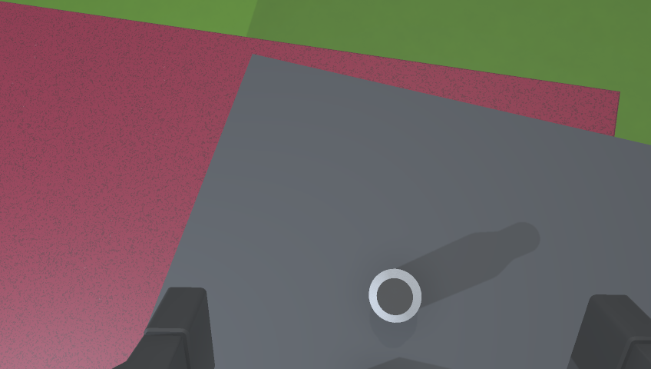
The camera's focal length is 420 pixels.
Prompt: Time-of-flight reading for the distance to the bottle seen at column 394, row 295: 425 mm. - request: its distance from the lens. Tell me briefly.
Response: From what you told me, 425 mm.

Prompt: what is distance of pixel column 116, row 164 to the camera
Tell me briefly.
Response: Depth: 666 mm.

